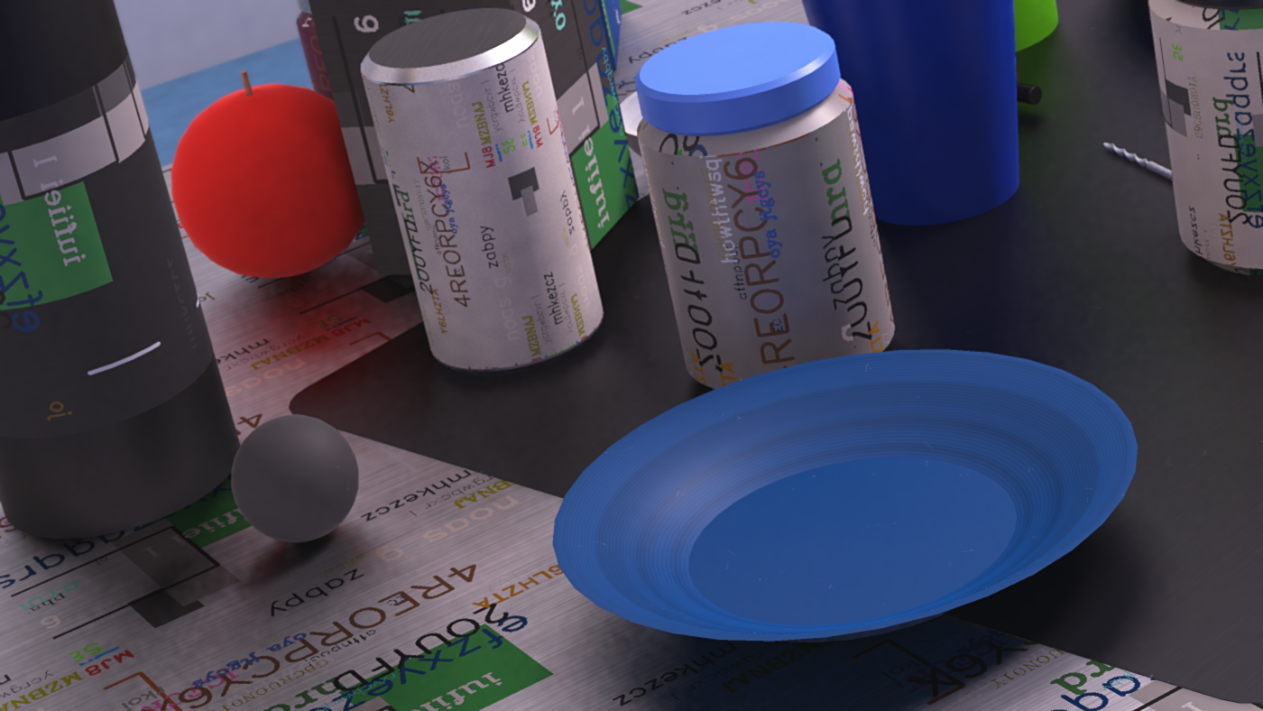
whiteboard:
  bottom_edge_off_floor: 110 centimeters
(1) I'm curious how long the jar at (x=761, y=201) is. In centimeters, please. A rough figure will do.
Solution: 12 centimeters
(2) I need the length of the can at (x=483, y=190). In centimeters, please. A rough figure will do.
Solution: 13 centimeters
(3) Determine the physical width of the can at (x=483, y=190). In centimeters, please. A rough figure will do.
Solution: 7 centimeters
